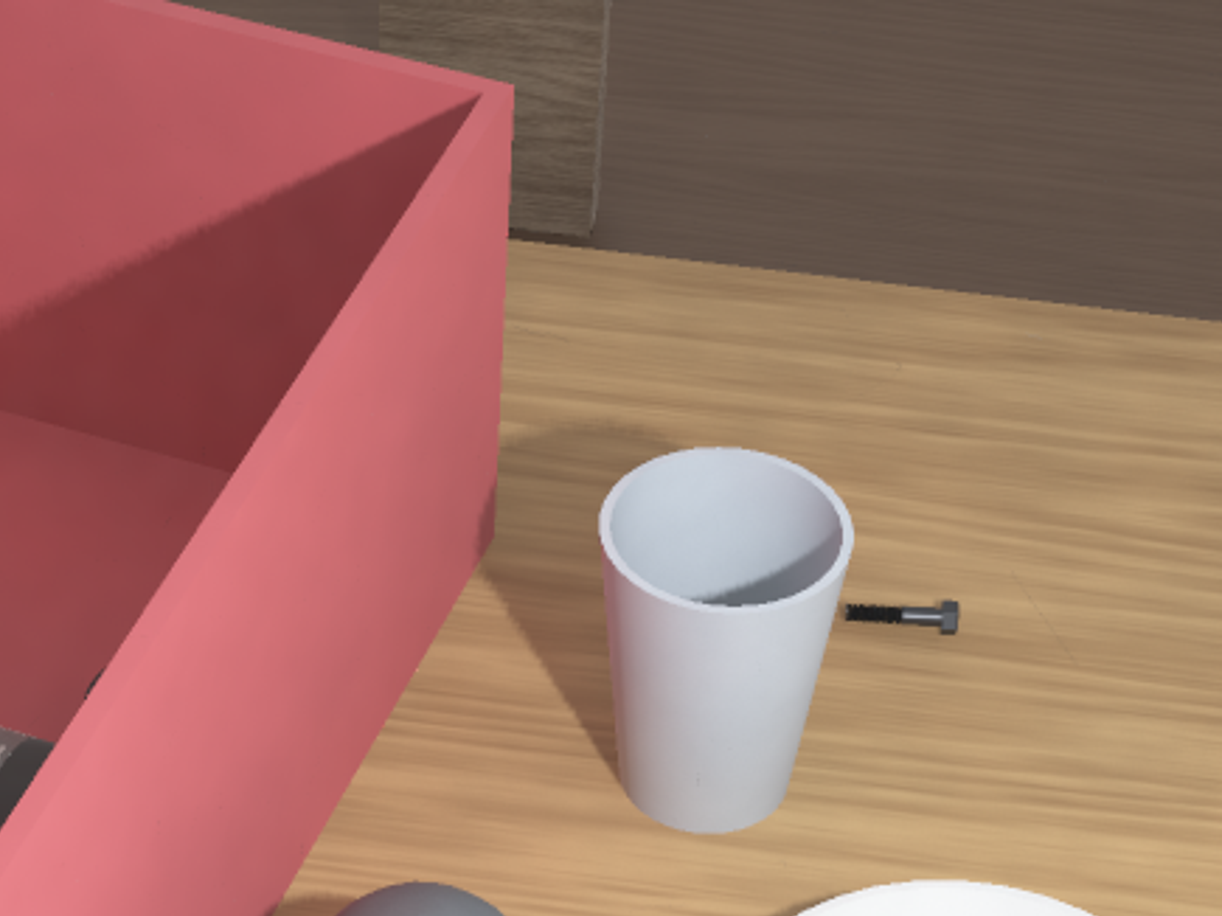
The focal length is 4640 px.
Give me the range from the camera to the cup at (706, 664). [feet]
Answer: 4.2
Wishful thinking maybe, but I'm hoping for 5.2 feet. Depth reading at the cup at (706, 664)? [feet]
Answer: 4.2
